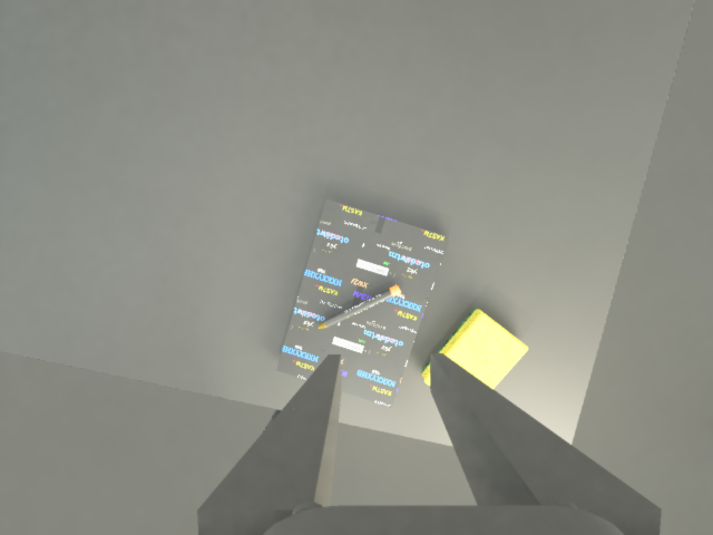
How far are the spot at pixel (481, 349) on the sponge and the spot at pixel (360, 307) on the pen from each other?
about 14.7 cm

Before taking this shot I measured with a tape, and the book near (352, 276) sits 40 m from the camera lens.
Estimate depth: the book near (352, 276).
It looks closer to 39.7 cm, so I'd double-check that 40 m.

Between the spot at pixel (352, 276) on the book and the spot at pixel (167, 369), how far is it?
about 27.6 cm

